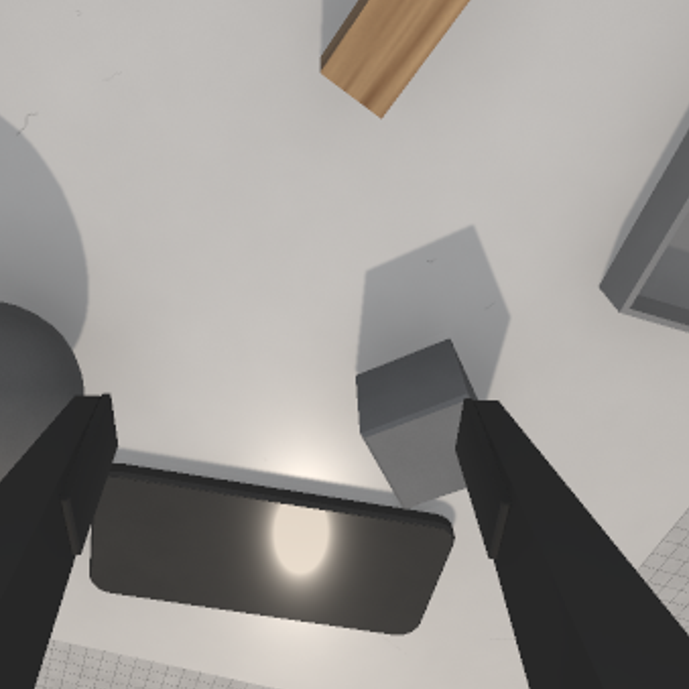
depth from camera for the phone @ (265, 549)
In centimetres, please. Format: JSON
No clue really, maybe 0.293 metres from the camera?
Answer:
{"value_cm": 30.1}
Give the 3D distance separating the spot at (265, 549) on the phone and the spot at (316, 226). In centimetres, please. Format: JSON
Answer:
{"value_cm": 15.1}
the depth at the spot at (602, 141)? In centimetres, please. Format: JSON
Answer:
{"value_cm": 22.1}
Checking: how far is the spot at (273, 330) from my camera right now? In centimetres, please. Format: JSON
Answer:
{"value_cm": 25.3}
